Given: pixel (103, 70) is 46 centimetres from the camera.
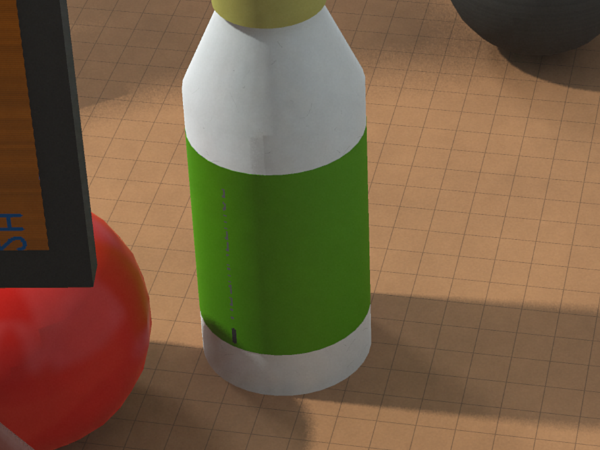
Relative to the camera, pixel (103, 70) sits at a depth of 46 centimetres.
